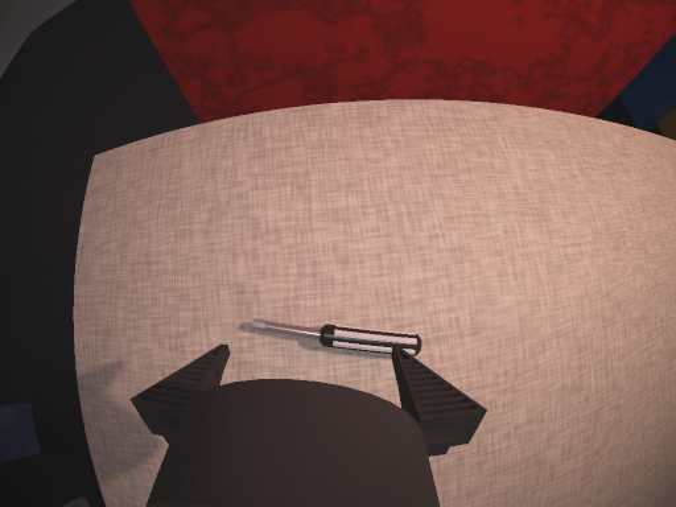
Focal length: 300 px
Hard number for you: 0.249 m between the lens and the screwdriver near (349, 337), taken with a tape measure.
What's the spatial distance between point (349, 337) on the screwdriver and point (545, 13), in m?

0.83 m

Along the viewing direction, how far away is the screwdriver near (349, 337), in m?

0.249 m

